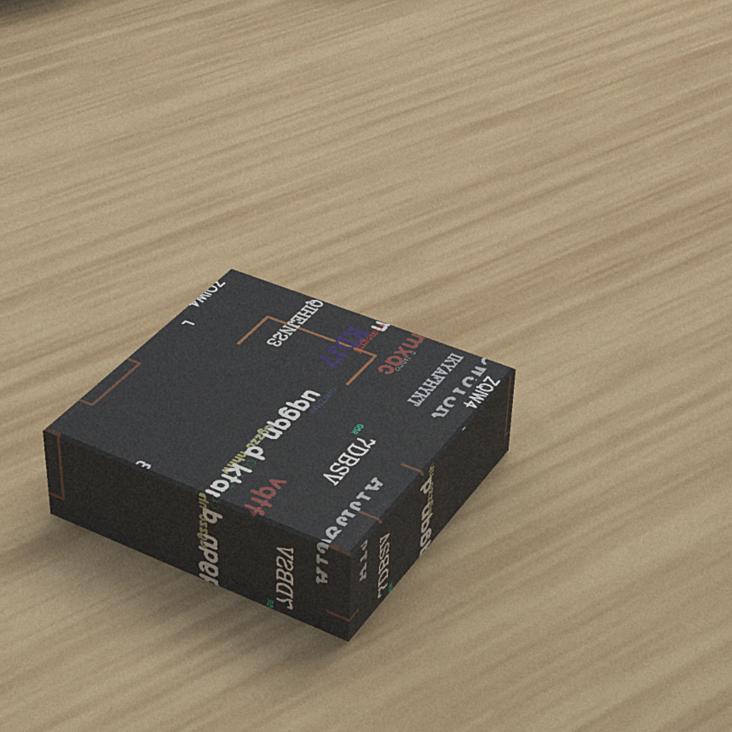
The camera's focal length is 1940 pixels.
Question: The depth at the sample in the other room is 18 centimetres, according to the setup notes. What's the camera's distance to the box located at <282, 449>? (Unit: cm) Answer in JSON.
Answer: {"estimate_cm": 44.5}

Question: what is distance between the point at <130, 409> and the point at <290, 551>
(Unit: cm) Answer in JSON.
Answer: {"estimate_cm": 5.7}

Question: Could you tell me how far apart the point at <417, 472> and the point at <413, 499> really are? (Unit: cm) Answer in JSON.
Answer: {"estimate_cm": 0.6}

